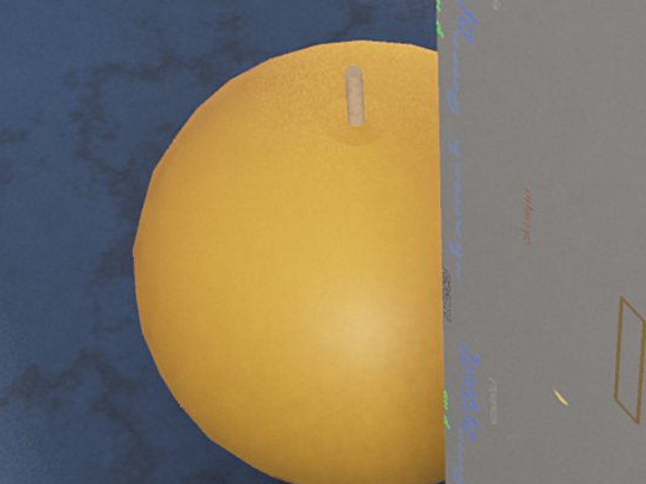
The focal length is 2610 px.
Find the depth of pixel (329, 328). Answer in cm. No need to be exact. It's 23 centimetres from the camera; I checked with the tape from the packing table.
23
